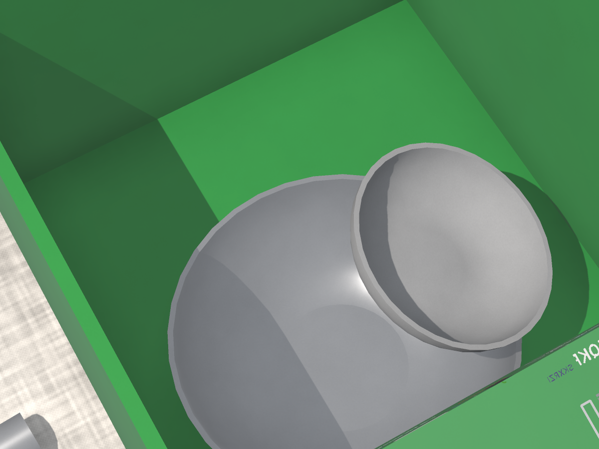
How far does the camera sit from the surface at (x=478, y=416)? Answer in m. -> 0.668 m
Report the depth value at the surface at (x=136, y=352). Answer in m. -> 0.812 m
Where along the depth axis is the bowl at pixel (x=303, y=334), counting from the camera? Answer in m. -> 0.812 m
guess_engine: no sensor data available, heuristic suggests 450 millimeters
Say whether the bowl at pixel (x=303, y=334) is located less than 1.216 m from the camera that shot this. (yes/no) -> yes
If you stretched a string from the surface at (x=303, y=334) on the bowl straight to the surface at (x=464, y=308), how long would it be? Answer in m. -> 0.106 m
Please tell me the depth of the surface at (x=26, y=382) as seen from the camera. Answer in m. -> 0.807 m
